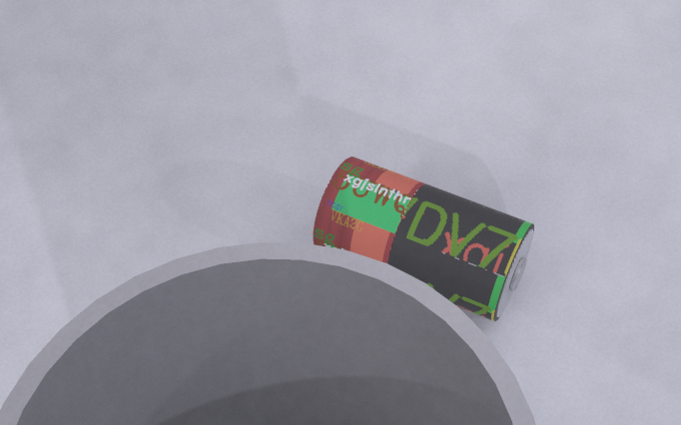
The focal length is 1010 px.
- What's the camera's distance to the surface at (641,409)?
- 24 centimetres
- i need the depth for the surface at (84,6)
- 32.9 centimetres
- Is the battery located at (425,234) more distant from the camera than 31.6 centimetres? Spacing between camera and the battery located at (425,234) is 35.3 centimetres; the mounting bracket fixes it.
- Yep
